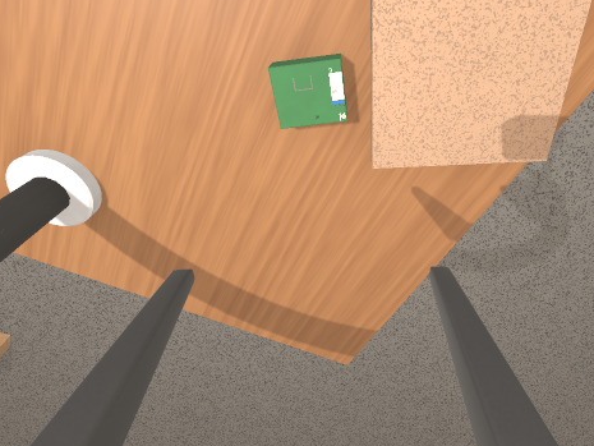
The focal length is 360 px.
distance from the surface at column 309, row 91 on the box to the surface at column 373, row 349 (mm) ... 1713
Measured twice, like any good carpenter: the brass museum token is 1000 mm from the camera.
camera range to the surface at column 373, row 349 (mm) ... 1811
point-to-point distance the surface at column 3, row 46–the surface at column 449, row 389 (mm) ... 2230
